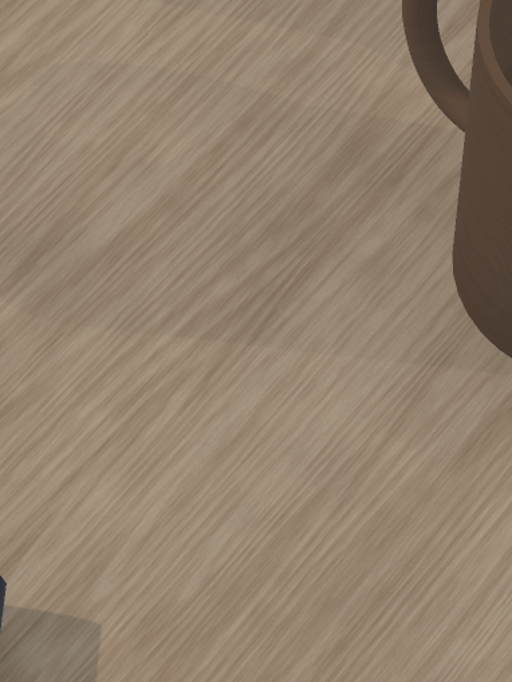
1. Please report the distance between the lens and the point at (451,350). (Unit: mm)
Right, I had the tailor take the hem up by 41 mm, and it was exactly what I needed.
648
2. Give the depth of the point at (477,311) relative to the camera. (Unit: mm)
645
